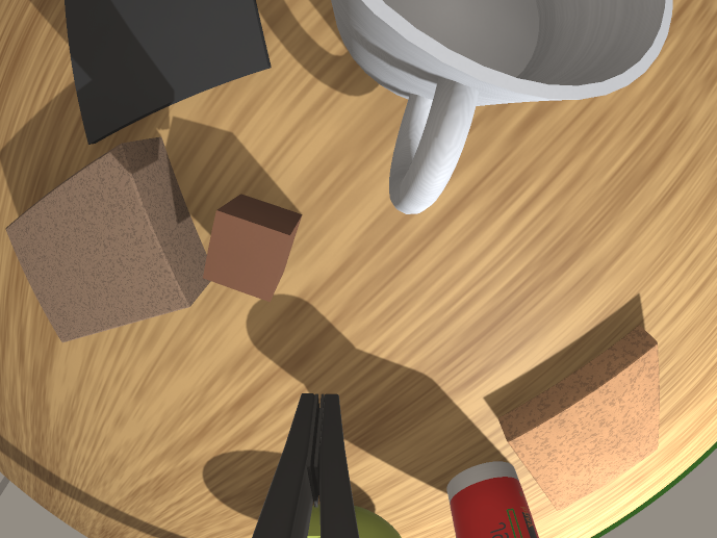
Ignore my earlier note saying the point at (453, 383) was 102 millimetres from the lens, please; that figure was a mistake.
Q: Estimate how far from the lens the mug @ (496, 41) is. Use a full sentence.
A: Along the camera's viewing axis, the mug @ (496, 41) is 114 millimetres out.
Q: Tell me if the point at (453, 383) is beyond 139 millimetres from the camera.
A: yep
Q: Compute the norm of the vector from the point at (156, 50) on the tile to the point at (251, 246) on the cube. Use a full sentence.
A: From the point at (156, 50) on the tile to the point at (251, 246) on the cube it is 98 millimetres.
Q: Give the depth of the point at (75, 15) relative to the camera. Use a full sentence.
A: The camera sees the point at (75, 15) at a depth of 98 millimetres.
